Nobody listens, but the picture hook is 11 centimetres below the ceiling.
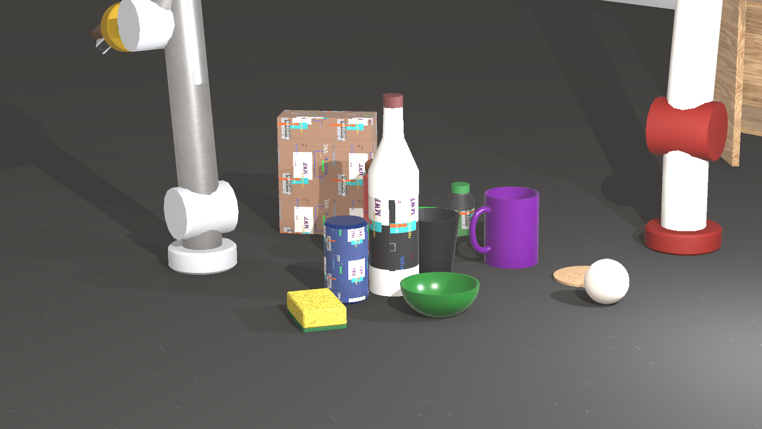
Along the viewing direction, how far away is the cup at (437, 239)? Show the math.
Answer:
True size ≈ 5.9 cm
Edges: (419, 240), (456, 240)
Size in pixels = 456 - 419 = 37 px
Focal length ≈ 1760 px
Depth = focal length × true size / size in pixels = 1760 × 5.9 / 37 = 280.6 cm
